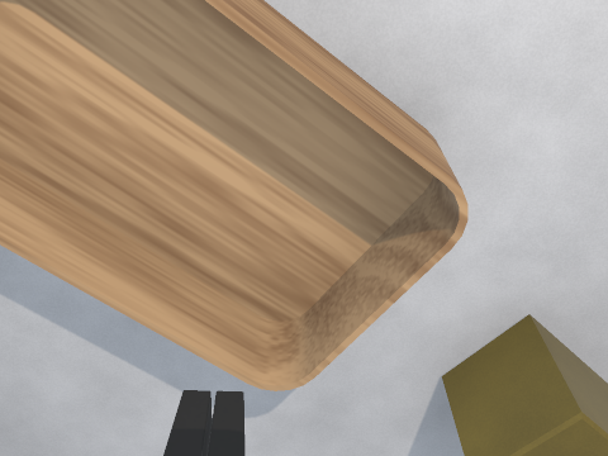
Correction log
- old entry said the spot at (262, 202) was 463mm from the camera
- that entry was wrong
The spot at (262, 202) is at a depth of 211mm.
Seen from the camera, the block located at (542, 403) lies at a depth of 207mm.
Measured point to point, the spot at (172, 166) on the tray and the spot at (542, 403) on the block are 150mm apart.
